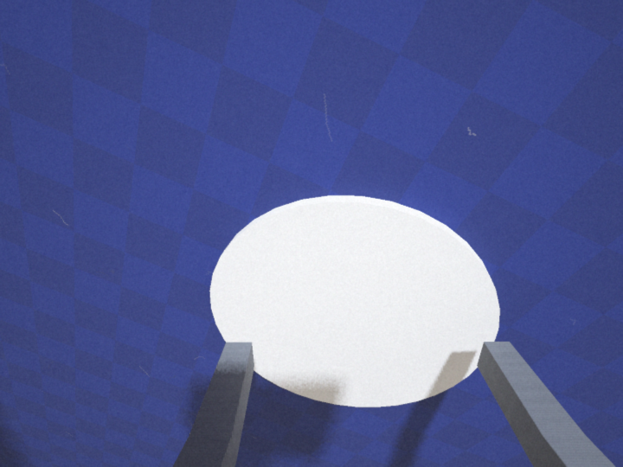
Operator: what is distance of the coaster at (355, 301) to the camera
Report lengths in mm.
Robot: 119 mm
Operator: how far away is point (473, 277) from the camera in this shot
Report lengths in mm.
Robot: 105 mm
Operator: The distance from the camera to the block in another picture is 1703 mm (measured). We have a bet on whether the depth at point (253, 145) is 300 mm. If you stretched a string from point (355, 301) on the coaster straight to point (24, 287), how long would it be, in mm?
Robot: 145 mm
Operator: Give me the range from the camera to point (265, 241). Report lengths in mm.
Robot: 110 mm
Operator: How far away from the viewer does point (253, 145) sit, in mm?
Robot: 97 mm
